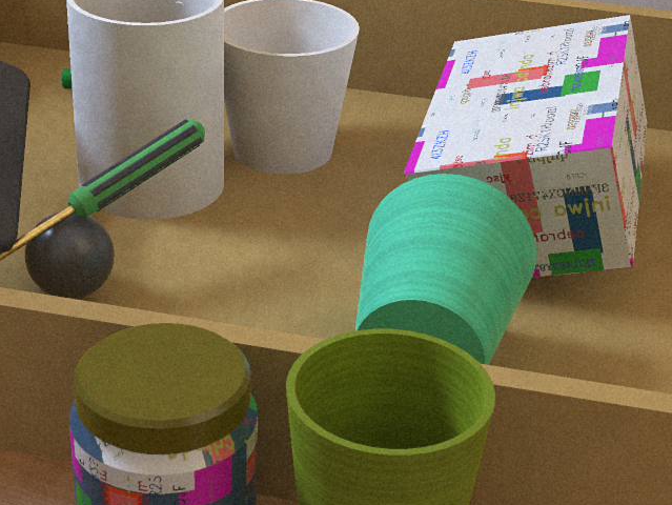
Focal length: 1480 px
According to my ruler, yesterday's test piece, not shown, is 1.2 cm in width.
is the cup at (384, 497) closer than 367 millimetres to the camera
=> no
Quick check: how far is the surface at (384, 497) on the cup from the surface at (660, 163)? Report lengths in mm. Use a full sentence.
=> The straight-line distance between the surface at (384, 497) on the cup and the surface at (660, 163) is 445 millimetres.
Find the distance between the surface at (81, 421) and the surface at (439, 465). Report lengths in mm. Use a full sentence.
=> The Euclidean distance from the surface at (81, 421) to the surface at (439, 465) measures 128 millimetres.
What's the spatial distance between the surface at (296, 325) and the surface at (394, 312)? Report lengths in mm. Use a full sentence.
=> Going straight from the surface at (296, 325) to the surface at (394, 312) covers 106 millimetres.
